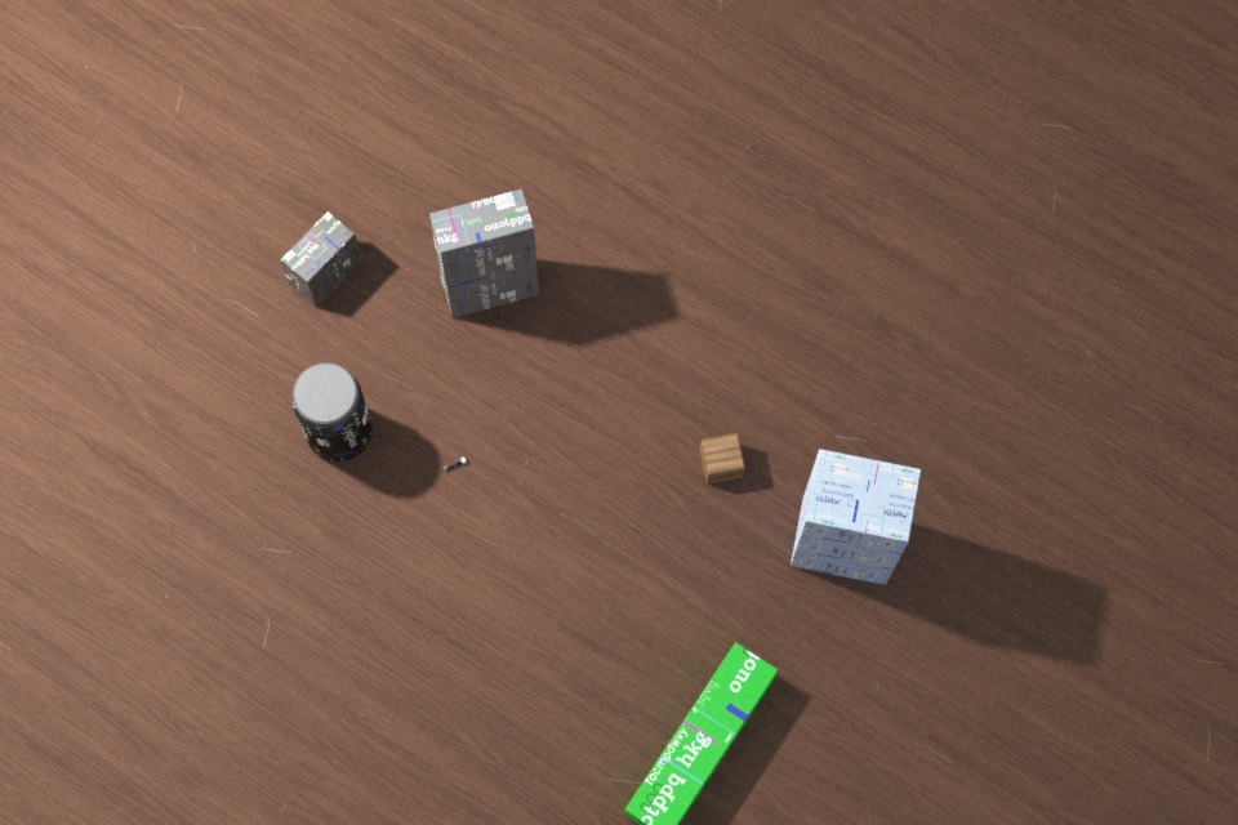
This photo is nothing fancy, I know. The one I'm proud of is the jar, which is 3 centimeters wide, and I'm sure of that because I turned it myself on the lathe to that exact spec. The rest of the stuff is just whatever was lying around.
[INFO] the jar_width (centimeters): 3
